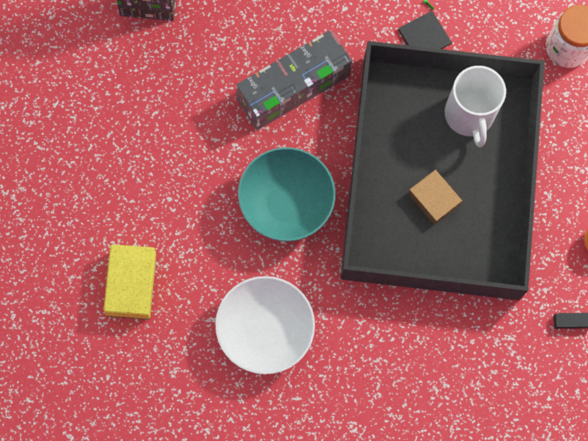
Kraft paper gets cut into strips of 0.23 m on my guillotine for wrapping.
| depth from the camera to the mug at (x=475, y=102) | 2.38 m. |
